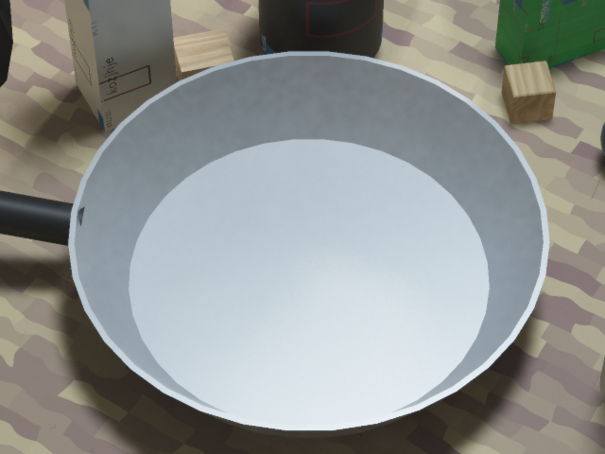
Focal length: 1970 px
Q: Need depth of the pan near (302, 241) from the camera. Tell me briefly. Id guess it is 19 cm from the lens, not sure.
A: Maybe 103.2 cm.
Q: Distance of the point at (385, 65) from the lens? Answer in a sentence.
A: It's about 105.4 cm away.
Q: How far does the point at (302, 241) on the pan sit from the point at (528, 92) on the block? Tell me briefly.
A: Estimated: 15.2 cm.
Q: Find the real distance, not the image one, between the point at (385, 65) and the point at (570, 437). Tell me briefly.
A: Around 22.7 cm.
